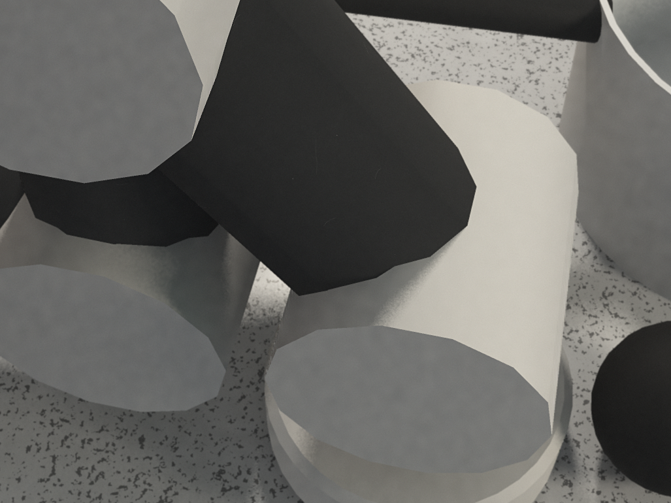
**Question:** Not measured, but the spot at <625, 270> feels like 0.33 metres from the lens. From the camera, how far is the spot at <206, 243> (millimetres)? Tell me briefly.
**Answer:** In camera coordinates, the spot at <206, 243> has a depth of 381 millimeters.

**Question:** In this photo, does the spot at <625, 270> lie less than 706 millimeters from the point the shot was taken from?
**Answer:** Yep.

